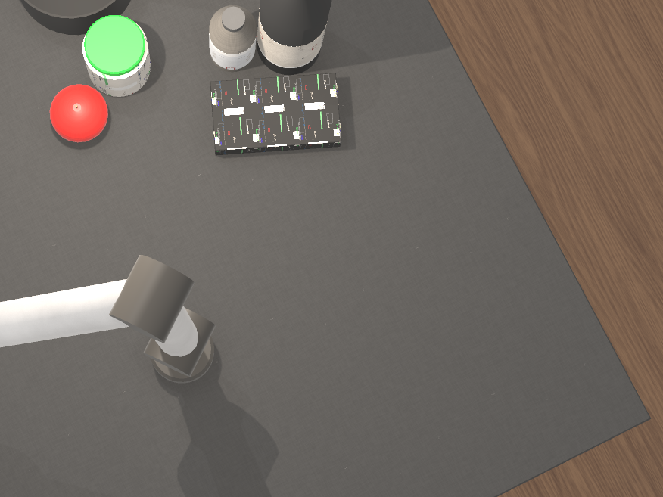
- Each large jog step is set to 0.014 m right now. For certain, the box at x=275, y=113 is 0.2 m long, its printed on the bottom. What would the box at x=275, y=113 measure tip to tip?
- According to the information above, 0.2 m.
